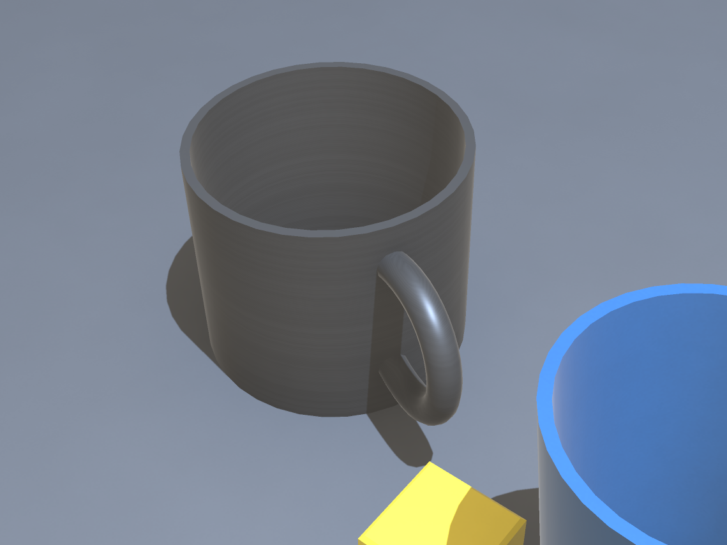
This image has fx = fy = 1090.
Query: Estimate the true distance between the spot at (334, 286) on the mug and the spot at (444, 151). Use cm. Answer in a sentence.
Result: A string stretched from the spot at (334, 286) on the mug to the spot at (444, 151) would measure 7.2 cm.
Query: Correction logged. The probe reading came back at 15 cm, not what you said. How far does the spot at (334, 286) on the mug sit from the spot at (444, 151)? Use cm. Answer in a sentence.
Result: The distance from the spot at (334, 286) on the mug to the spot at (444, 151) is 15 cm.
